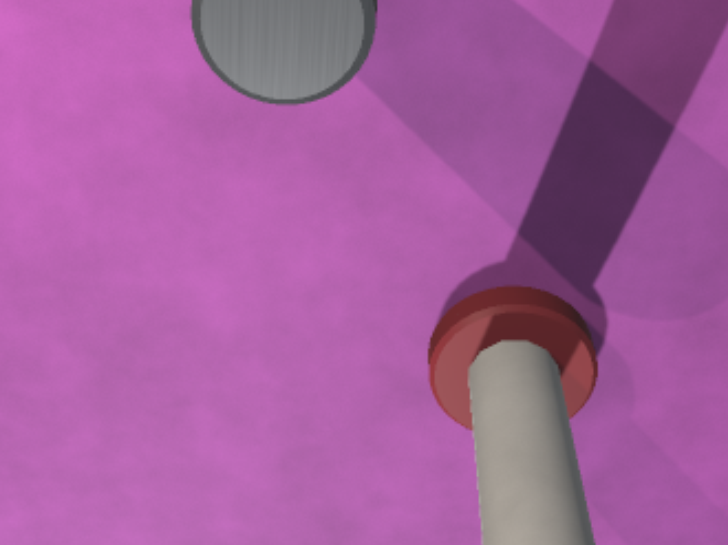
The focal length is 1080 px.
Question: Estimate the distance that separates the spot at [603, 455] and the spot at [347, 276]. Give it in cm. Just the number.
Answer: 19

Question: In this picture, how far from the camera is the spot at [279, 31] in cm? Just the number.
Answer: 37.8

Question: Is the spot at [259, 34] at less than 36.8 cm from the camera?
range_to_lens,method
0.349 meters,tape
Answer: Yes

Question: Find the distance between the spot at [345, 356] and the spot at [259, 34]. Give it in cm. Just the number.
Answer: 24.4

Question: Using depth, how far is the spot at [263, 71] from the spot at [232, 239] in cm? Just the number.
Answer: 17.8

